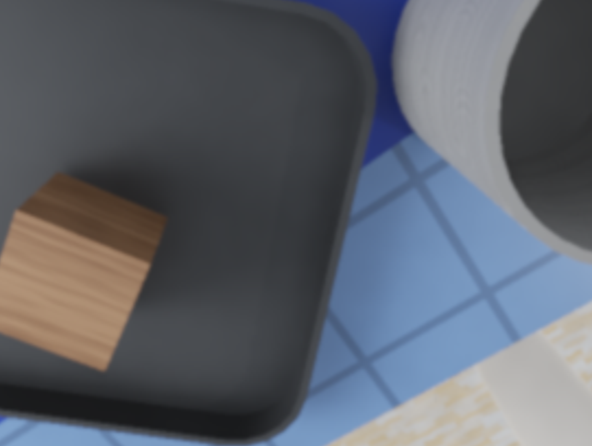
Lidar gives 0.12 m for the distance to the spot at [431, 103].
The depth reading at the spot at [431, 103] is 0.12 m.
